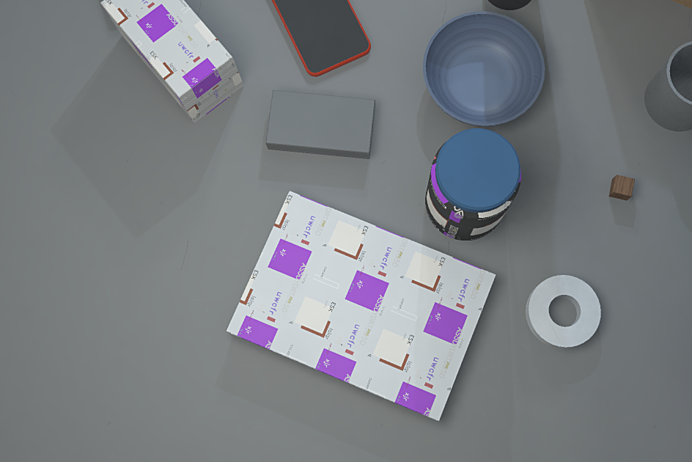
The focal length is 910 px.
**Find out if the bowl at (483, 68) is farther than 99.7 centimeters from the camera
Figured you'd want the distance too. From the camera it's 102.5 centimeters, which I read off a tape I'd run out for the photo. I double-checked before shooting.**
yes

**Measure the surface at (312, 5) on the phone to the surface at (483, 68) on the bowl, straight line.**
21 centimeters

